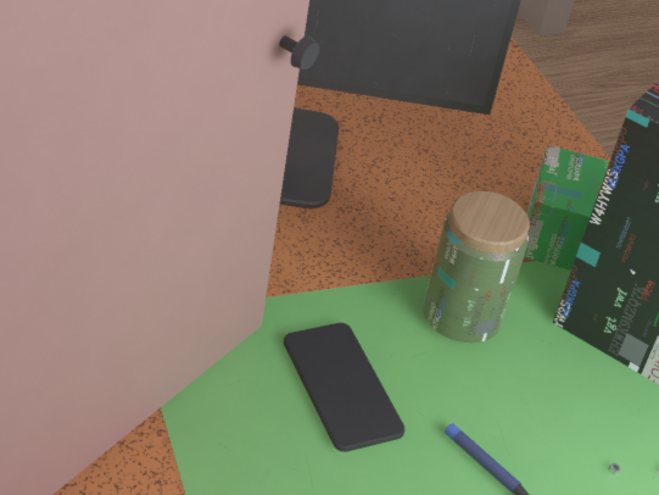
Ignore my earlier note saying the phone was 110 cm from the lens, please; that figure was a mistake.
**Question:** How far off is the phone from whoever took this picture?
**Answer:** 127 cm.

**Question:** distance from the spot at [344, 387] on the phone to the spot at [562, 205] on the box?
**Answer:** 32 cm.

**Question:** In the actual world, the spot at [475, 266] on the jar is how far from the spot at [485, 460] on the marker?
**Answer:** 18 cm.

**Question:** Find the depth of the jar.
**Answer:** 127 cm.

